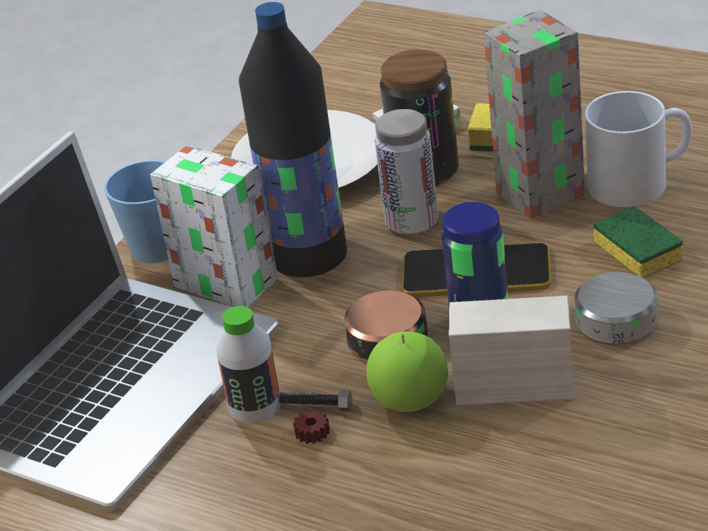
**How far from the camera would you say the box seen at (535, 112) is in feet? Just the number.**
6.3

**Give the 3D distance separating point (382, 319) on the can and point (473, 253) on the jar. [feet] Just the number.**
0.4

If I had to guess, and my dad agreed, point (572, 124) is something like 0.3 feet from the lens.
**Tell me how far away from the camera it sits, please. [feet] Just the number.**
6.5

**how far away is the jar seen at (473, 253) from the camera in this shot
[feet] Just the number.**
5.8

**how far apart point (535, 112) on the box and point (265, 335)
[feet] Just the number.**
1.4

